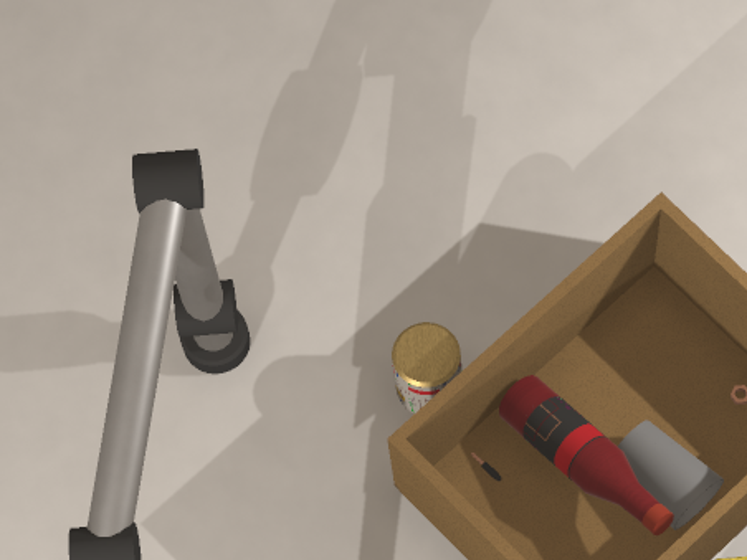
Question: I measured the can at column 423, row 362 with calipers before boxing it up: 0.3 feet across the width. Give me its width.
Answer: 0.3 feet

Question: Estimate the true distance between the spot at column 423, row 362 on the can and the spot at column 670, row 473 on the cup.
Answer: 1.1 feet

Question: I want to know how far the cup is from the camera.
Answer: 11 feet

